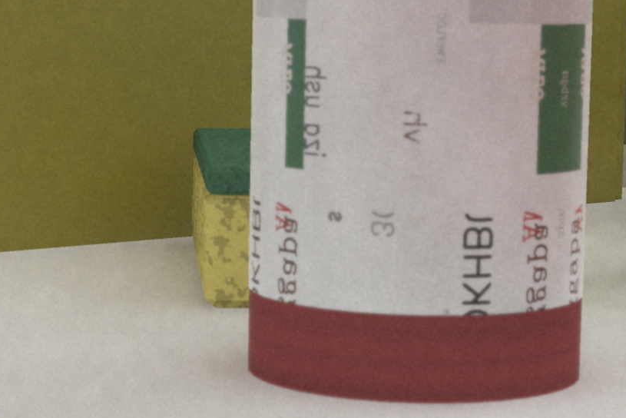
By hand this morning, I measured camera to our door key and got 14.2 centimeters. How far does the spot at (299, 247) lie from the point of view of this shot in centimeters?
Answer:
Looks like 34.7 centimeters.
